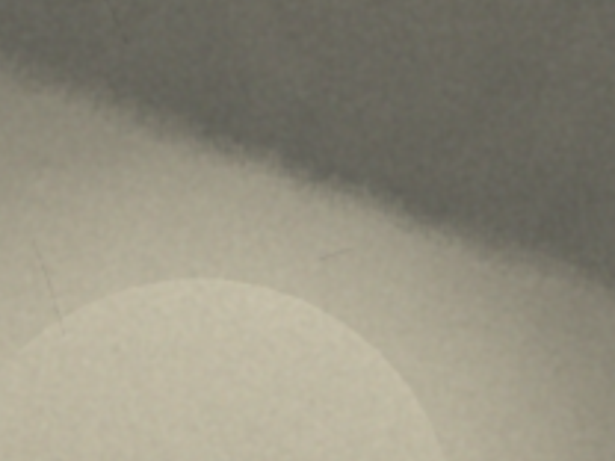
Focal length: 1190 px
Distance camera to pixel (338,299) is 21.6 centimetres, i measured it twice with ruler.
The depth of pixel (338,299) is 21.6 centimetres.
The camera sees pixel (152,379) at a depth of 21.2 centimetres.
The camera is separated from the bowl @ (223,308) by 21.5 centimetres.
